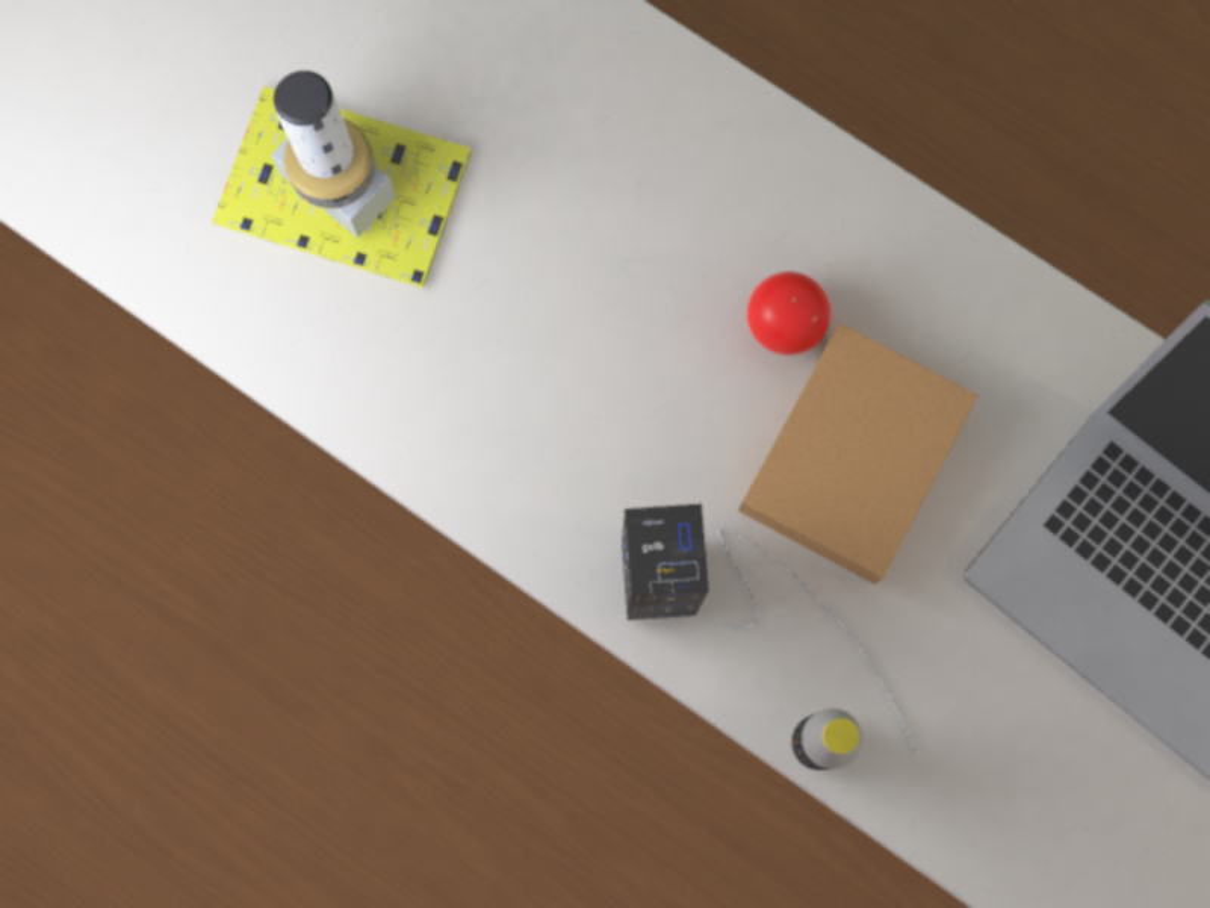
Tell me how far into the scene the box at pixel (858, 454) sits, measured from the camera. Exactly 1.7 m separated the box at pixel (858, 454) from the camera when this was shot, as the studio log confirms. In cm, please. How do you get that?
Depth ≈ 170.0 cm (from the question)
No estimate is needed, so the answer is 170.0 cm.
